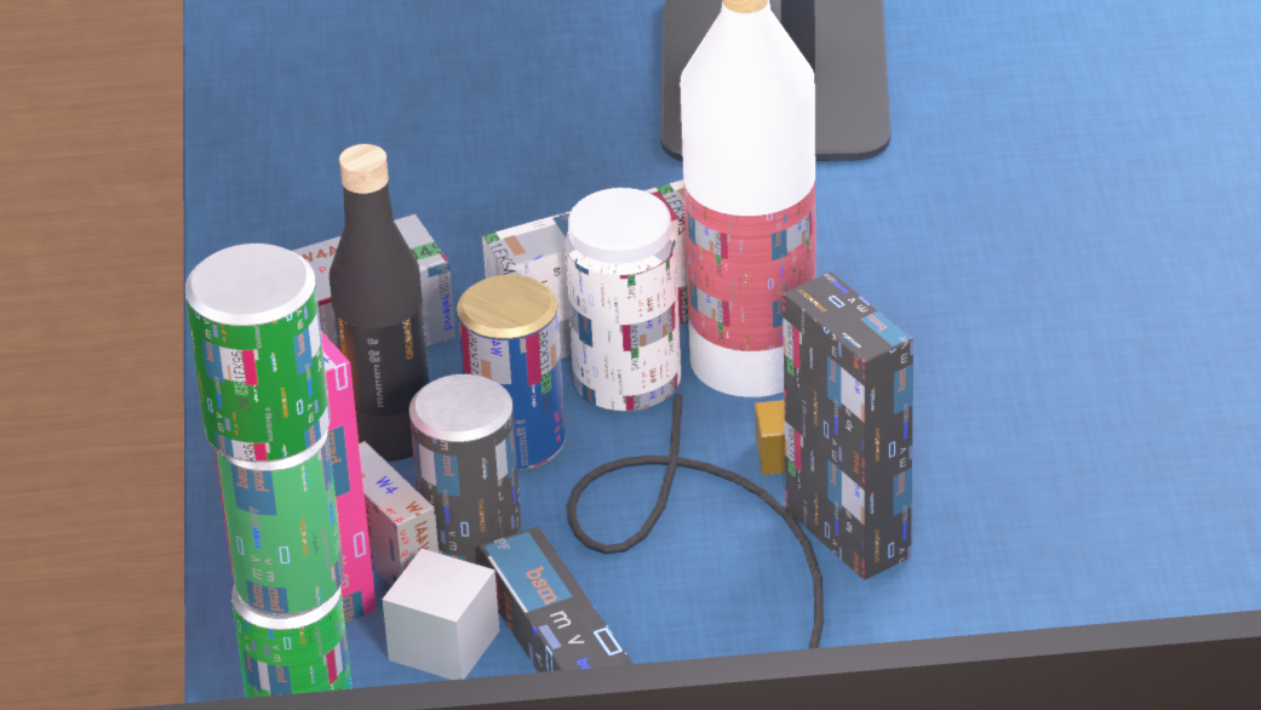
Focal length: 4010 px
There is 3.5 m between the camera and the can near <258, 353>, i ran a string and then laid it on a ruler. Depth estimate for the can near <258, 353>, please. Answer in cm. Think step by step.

Distance ≈ 350.0 cm (from the question)
So the depth is 350.0 cm.
